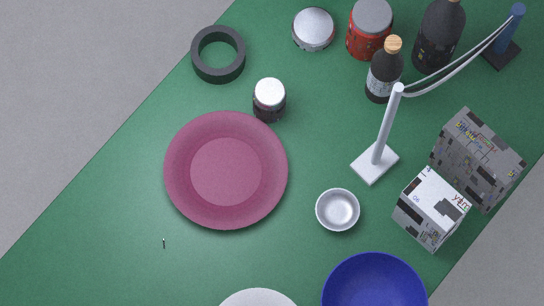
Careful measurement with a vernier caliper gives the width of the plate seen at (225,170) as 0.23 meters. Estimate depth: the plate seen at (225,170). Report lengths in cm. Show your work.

Real size = 23.0 cm (from the question)
Edges: (163, 170), (287, 170)
Apparent size = 287 - 163 = 124 px
Focal length ≈ 1200 px
Depth = focal length × real size / apparent size = 1200 × 23.0 / 124 = 222.6 cm
